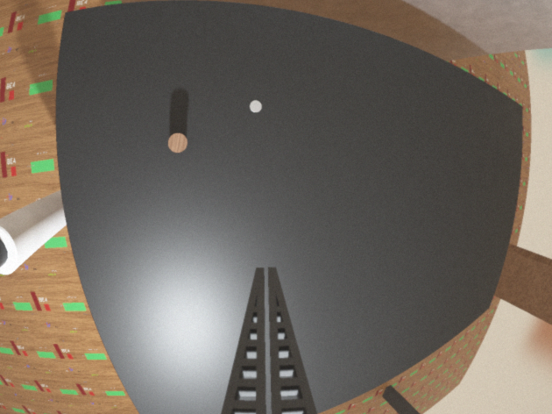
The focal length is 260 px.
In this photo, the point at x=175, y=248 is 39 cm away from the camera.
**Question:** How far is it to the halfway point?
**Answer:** 19.5 cm

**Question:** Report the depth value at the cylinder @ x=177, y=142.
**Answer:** ~31 cm

